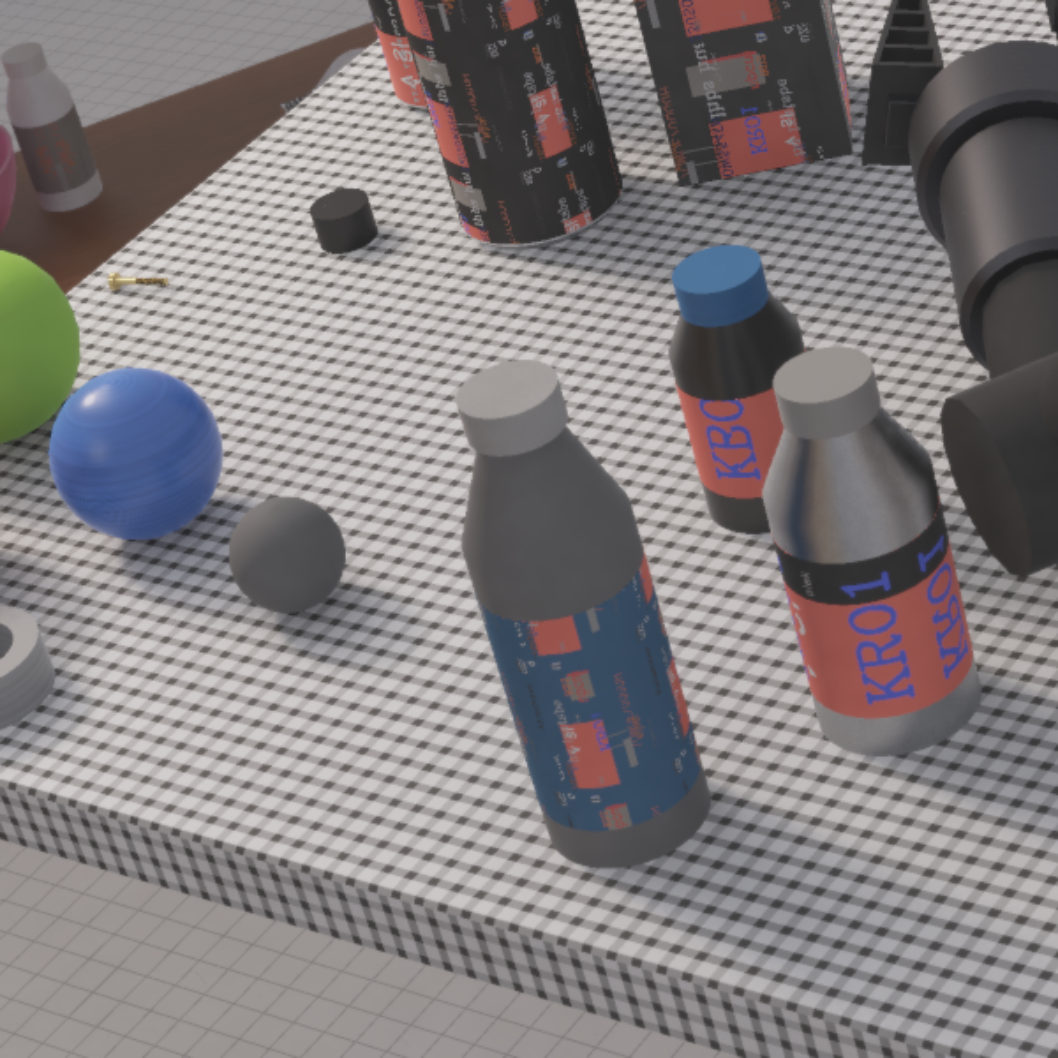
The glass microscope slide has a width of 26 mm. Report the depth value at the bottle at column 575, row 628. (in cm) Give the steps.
Real span ≈ 5.1 cm
Opposite edges: (488, 637), (654, 589)
Span in the image = √((654 − 488)² + (637 − 589)²) = 173 px
Focal length ≈ 3780 px
Depth = focal length × real span / span in the image = 3780 × 5.1 / 173 = 111.4 cm
